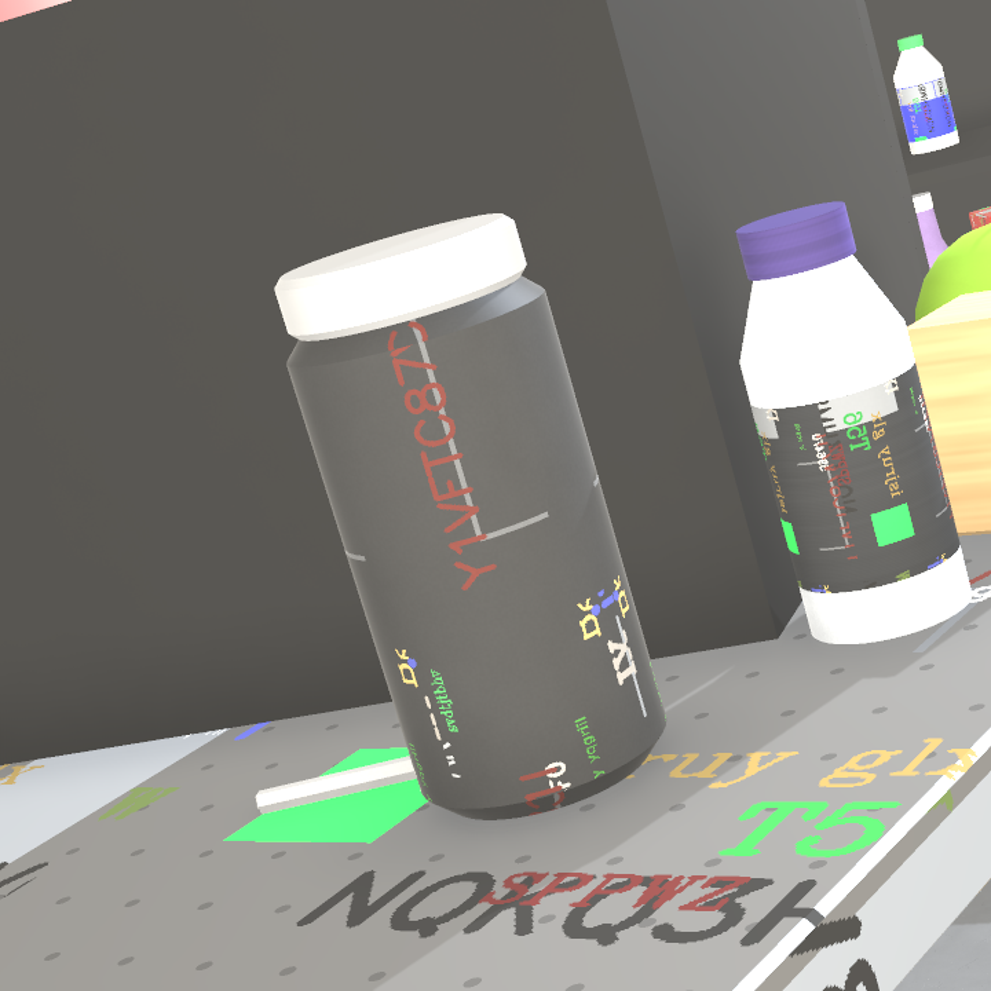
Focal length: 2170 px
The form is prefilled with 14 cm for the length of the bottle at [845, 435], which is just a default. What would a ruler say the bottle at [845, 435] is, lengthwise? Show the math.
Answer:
Distance ≈ 57.7 cm
Edge pixels: (789, 210), (896, 636)
Apparent span = √((896 - 789)² + (636 - 210)²) = 439 px
Physical span = distance × apparent span / focal length = 57.7 × 439 / 2170 = 11.7 cm
